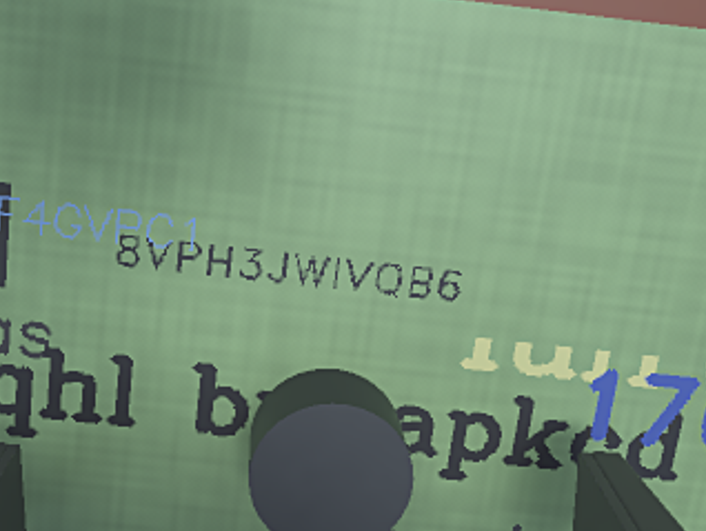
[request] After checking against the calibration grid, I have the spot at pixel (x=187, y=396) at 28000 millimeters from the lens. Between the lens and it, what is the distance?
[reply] 28000 millimeters can't be right. It looks like about 130 millimeters.
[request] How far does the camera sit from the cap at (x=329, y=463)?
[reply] 122 millimeters.
